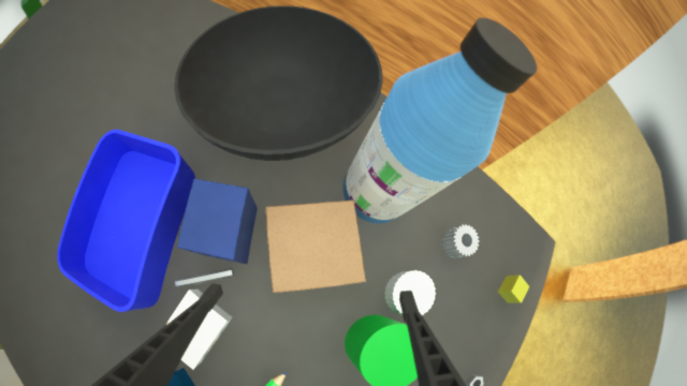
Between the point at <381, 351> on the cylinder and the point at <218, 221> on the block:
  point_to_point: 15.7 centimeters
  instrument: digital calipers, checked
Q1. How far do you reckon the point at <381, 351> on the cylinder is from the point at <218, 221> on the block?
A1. 15.7 centimeters

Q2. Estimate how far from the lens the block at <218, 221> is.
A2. 18.1 centimeters

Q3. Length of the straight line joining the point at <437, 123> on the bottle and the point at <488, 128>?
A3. 2.9 centimeters

